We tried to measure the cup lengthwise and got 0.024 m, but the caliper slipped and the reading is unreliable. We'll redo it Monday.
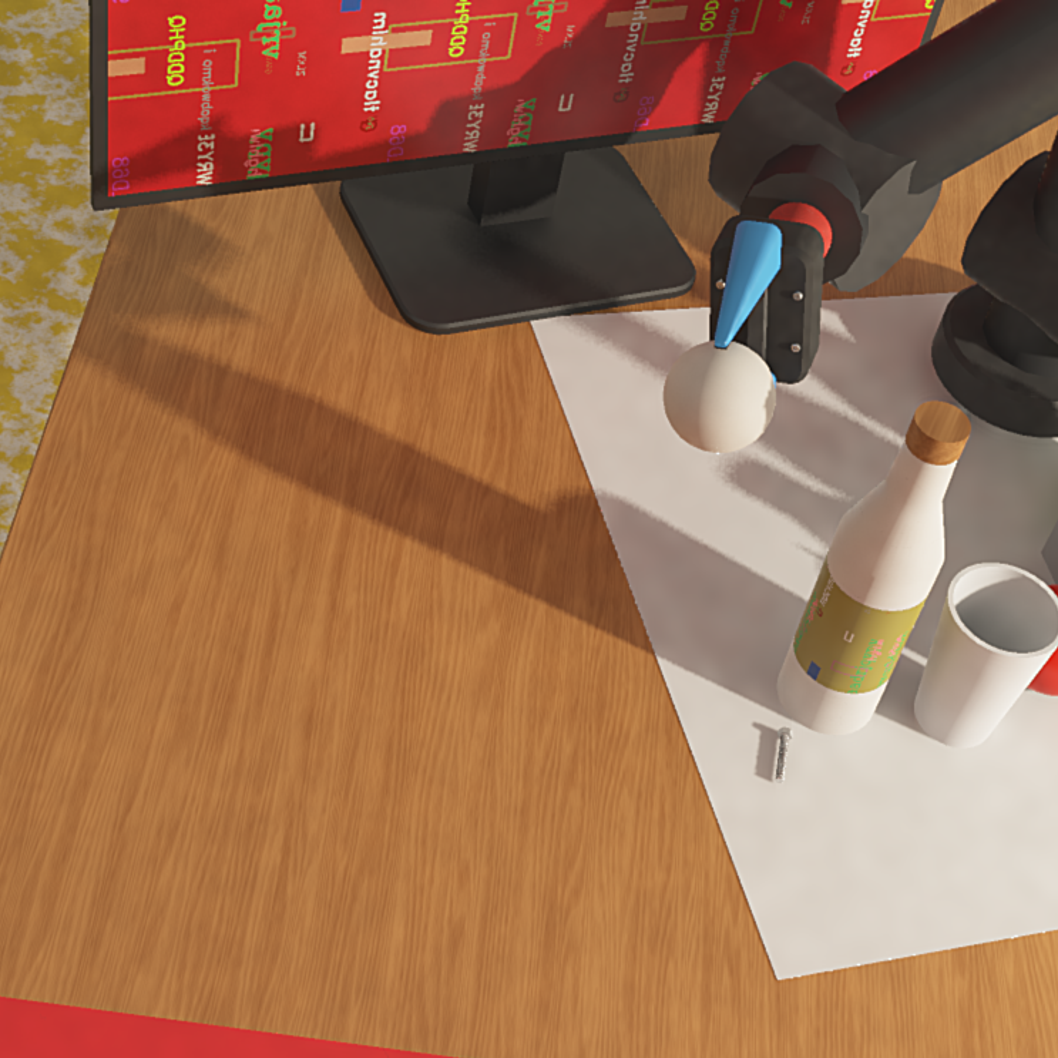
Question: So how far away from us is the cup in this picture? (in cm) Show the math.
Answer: True span ~ 11.0 cm
Edge pixels: (919, 724), (1033, 576)
Span in the image = sqrt((1033 - 919)**2 + (724 - 576)**2) = 187 px
Focal length ~ 2030 px
Distance from the camera = focal length * true span / span in the image = 2030 * 11.0 / 187 = 119.4 cm
